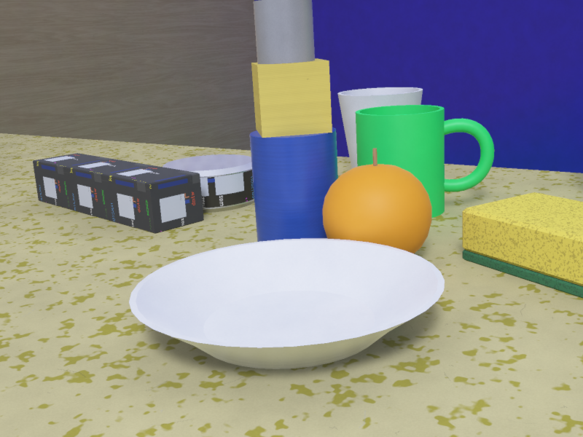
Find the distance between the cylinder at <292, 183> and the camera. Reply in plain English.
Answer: The z-distance from the camera to the cylinder at <292, 183> is 45.1 centimeters.
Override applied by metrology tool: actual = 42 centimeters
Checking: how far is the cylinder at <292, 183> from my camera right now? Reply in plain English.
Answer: The depth of the cylinder at <292, 183> is 42 centimeters.
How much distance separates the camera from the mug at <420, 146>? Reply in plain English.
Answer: The depth of the mug at <420, 146> is 48.8 centimeters.
